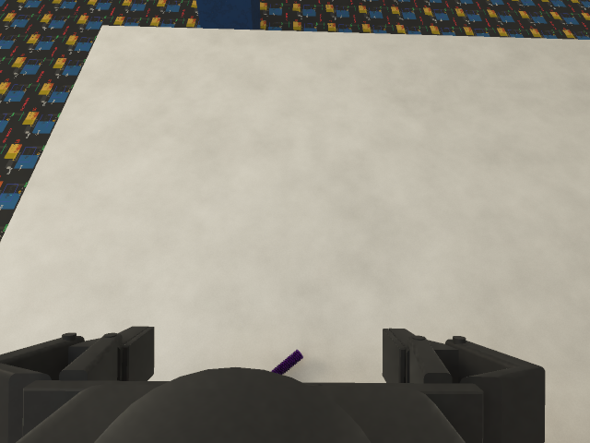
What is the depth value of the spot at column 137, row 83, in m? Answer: around 0.44 meters
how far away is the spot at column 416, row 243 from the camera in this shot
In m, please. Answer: around 0.337 meters
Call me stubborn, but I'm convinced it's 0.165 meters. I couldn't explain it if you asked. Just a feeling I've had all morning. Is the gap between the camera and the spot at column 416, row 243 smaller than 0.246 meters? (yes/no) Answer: no
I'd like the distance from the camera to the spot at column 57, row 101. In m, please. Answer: around 1.492 meters
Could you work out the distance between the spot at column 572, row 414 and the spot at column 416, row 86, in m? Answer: around 0.356 meters
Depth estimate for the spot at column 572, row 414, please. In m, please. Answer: around 0.266 meters
